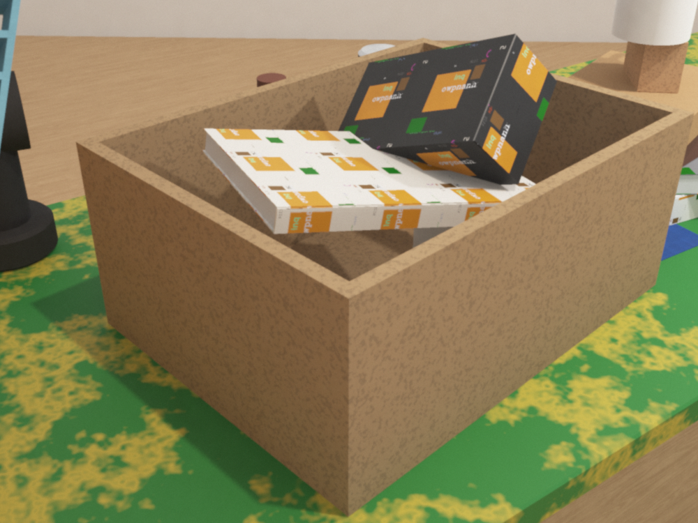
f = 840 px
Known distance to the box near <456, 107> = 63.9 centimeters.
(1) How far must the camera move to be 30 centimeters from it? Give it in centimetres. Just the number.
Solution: 33.9
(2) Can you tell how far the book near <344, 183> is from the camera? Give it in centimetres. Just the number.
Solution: 60.2
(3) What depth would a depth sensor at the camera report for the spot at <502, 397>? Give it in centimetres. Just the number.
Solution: 63.8
